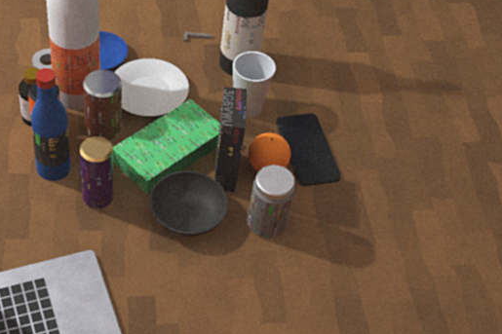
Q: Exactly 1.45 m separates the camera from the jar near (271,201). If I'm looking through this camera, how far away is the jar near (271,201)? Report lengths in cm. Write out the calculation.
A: Depth = 145.0 cm (as stated)
Answer: 145.0 cm
